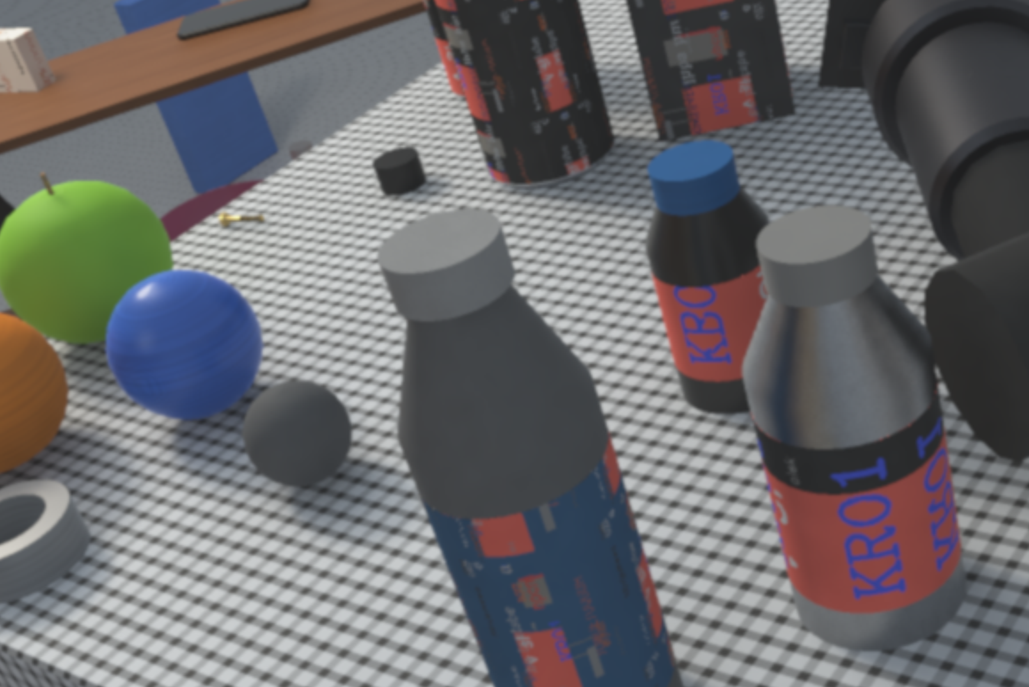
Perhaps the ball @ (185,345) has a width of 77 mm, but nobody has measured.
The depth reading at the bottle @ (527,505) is 373 mm.
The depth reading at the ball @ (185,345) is 599 mm.
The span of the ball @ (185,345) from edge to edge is 59 mm.
